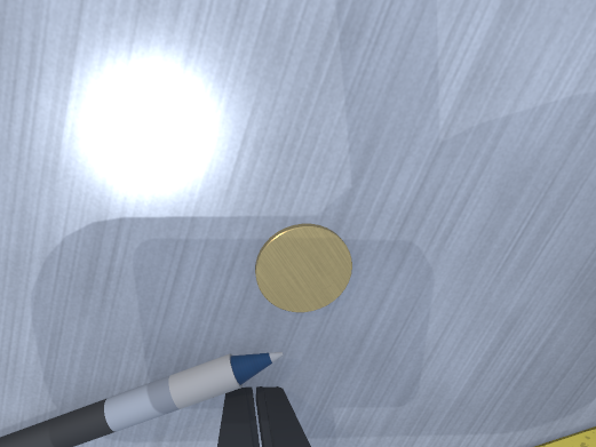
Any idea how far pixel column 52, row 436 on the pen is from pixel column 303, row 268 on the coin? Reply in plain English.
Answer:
Around 7.2 centimeters.
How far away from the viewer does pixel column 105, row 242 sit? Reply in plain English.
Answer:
About 9.3 centimeters.
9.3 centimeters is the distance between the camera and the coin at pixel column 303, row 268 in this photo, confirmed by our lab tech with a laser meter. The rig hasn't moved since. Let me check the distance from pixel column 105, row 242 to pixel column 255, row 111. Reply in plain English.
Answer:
It comes to 3.8 centimeters.
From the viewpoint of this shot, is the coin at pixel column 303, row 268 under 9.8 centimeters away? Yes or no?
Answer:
Yes
